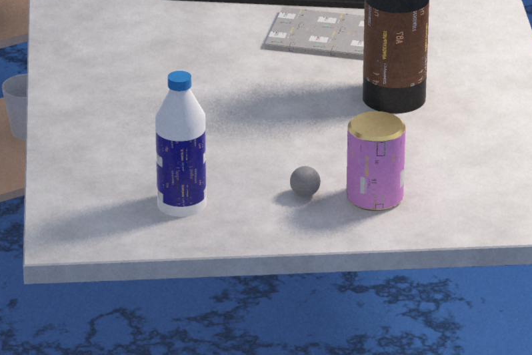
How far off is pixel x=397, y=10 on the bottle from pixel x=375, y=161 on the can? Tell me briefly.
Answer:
Roughly 0.9 feet.
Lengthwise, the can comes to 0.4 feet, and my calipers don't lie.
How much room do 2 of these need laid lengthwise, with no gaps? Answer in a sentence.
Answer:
Going by the figure you gave, it's 0.8 feet.
